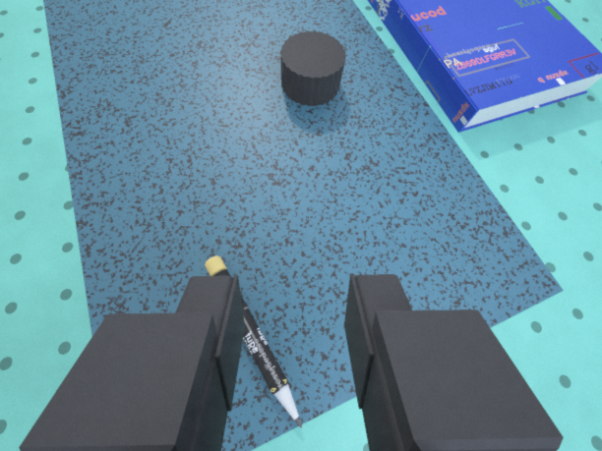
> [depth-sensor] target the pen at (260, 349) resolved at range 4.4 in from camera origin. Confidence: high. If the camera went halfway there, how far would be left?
2.2 in
